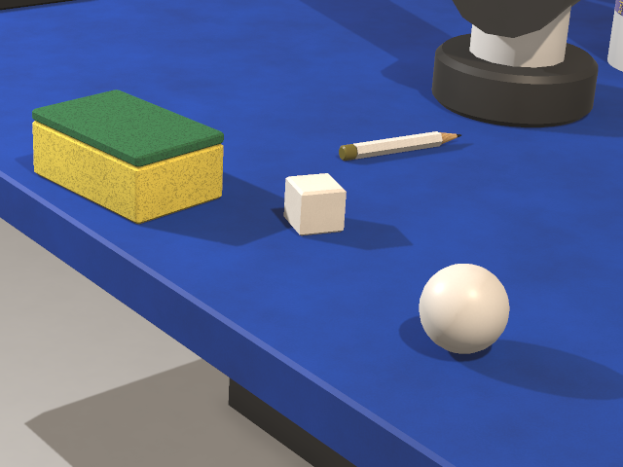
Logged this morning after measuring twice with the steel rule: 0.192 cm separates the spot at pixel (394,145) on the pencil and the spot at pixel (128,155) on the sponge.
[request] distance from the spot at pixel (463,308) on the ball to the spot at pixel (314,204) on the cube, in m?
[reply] Roughly 0.147 m.
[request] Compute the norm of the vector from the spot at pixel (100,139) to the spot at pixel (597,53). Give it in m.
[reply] It's about 0.484 m.
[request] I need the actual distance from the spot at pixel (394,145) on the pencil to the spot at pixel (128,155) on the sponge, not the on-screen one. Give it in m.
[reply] I think there's been a mix-up: it looks like 0.192 m, not 0.192 cm.
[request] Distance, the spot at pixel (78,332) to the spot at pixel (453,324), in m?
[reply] Around 1.712 m, point to point.
